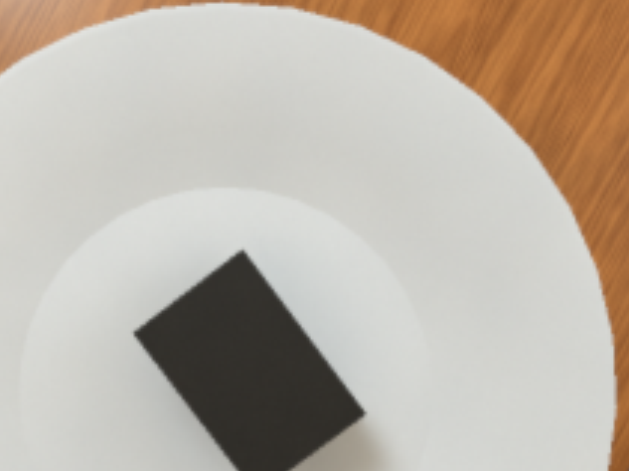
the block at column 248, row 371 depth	21 cm
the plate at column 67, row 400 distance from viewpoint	22.9 cm
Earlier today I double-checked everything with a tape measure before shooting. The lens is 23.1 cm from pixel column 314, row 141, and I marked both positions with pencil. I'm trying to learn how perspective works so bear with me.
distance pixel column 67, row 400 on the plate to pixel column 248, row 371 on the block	7.2 cm
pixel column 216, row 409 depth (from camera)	19.6 cm
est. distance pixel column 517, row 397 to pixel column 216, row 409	10.3 cm
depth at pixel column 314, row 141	23.1 cm
